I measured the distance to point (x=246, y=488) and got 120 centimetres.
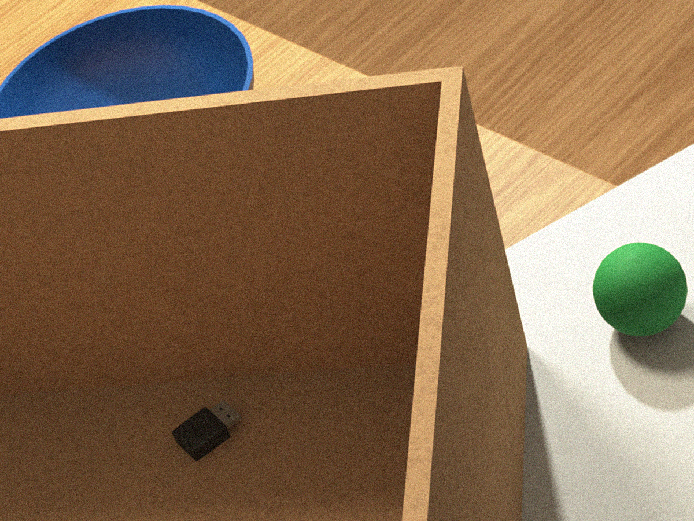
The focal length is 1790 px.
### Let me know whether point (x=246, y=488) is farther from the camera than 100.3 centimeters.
Yes

